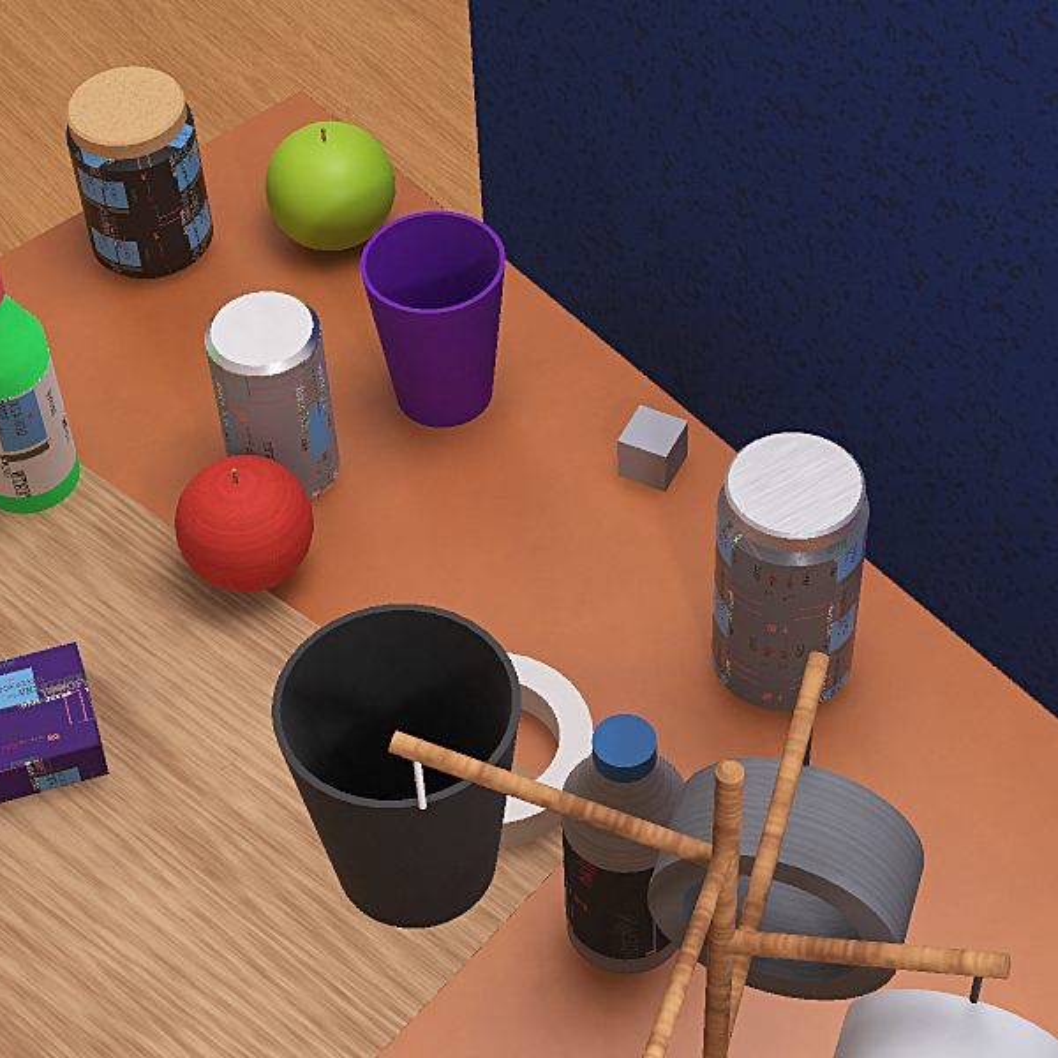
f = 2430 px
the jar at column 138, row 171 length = 133 mm.
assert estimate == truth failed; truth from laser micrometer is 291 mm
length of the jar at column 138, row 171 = 291 mm.
